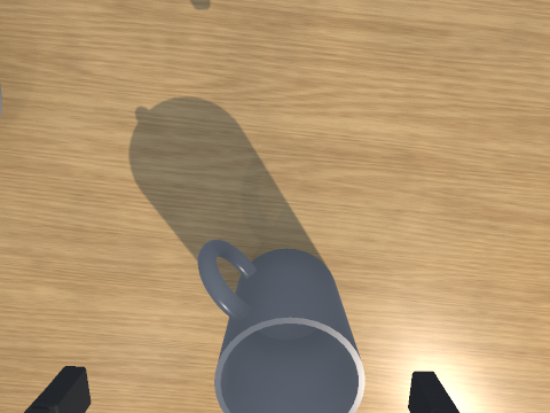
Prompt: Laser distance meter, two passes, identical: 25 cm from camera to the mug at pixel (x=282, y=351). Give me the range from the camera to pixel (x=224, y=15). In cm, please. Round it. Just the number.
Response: 21

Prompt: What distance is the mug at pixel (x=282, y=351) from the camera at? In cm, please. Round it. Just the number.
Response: 25

